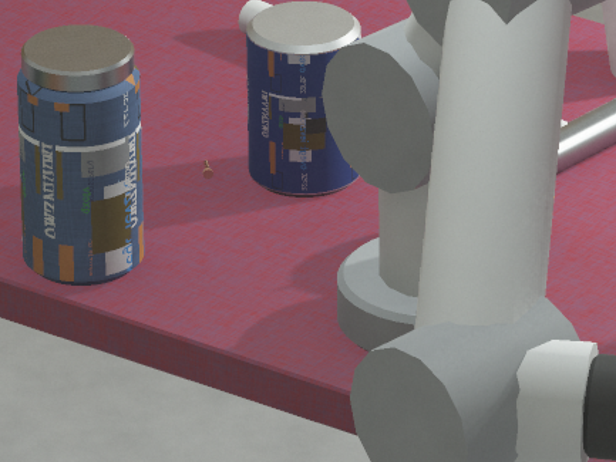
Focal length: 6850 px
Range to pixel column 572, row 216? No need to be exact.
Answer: 4.4 m.
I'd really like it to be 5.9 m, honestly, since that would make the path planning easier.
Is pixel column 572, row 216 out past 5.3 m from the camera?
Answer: Nope.
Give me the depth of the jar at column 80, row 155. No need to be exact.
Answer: 4.3 m.
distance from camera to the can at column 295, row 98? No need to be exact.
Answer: 4.4 m.
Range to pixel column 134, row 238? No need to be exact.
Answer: 4.3 m.
